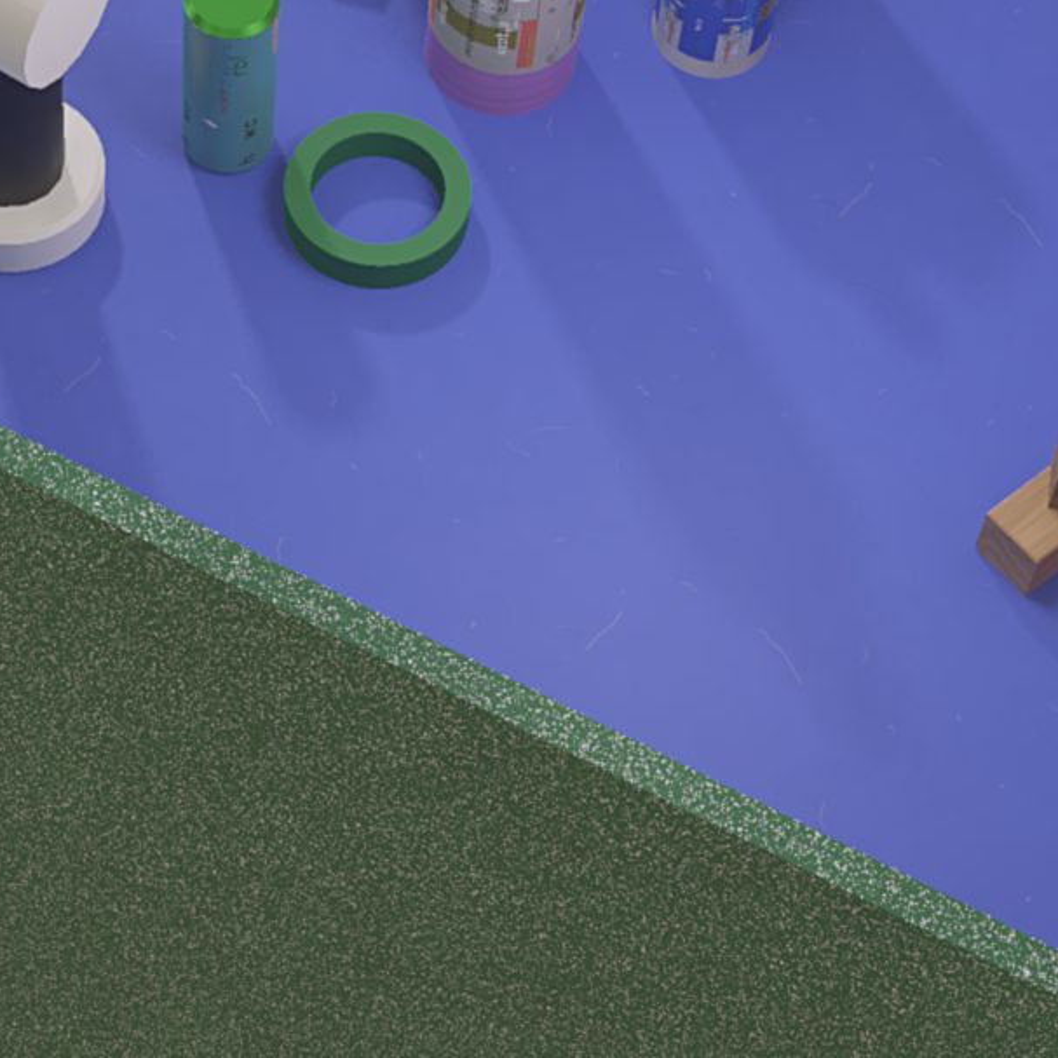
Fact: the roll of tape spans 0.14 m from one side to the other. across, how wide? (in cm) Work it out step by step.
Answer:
Real size: about 14.0 cm (your figure)
Answer: 14.0 cm
